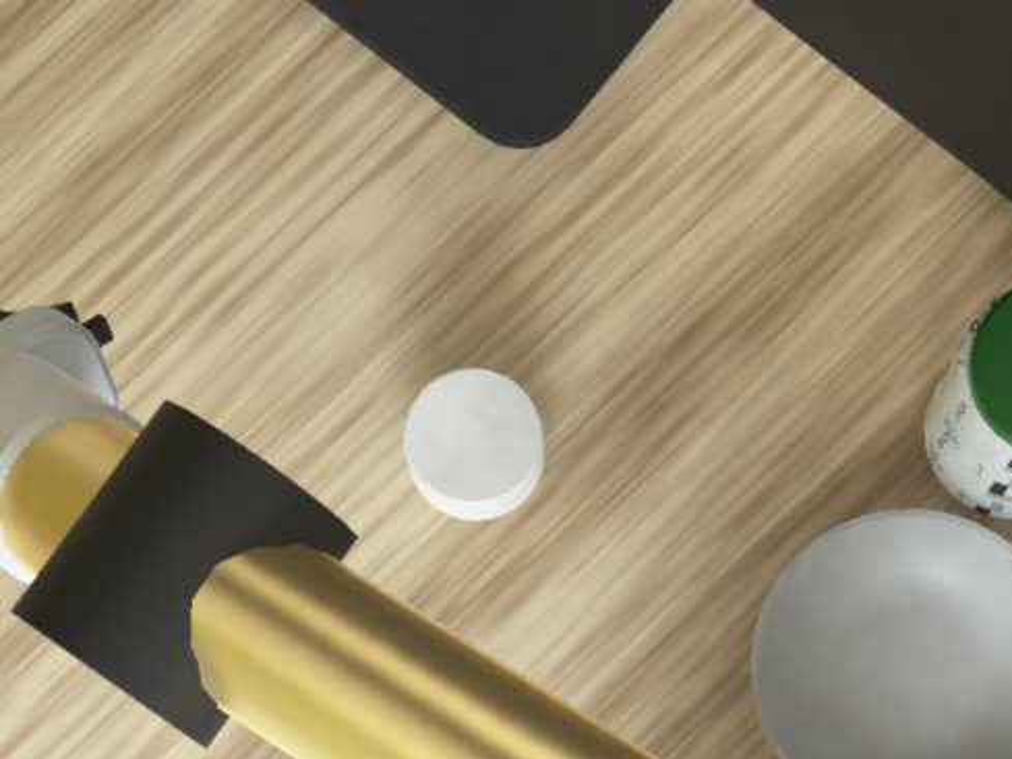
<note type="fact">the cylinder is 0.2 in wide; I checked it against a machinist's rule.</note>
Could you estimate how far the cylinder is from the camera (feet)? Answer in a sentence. Its depth is about 4.5 feet.
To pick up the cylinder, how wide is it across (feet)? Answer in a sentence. About 0.2 feet, going by the photo. Is 0.2 in a typo?
